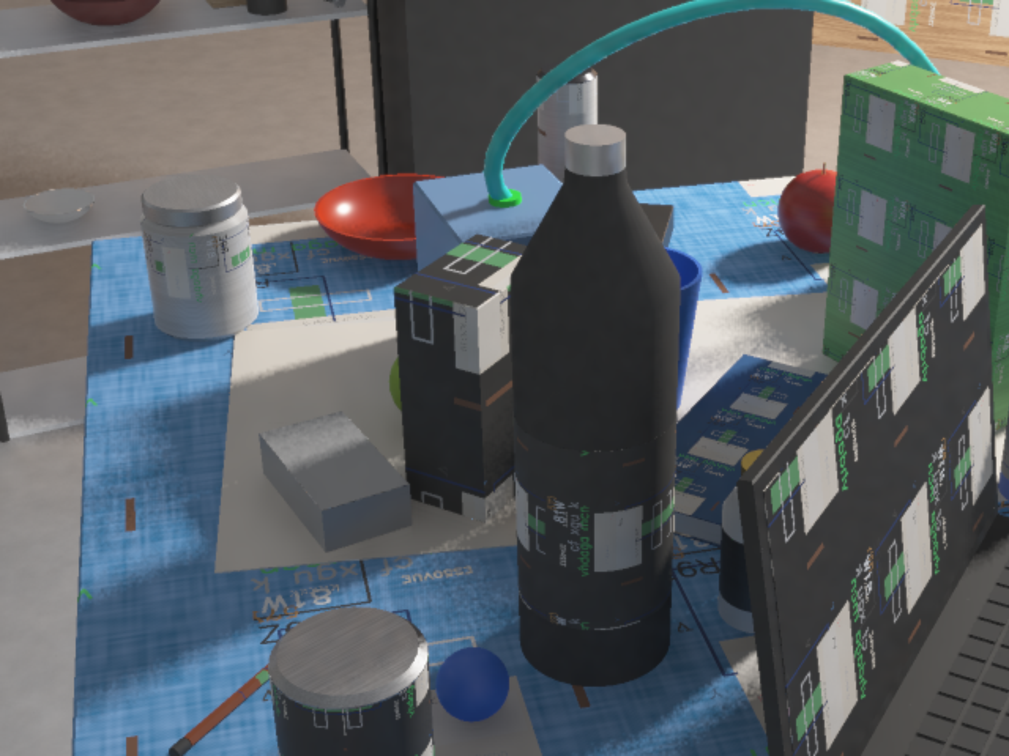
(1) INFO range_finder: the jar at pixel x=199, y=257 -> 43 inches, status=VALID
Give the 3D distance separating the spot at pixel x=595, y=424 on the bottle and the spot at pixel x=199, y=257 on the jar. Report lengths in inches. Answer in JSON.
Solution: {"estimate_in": 18.2}
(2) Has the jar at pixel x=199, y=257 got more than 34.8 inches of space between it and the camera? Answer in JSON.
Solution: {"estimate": true}
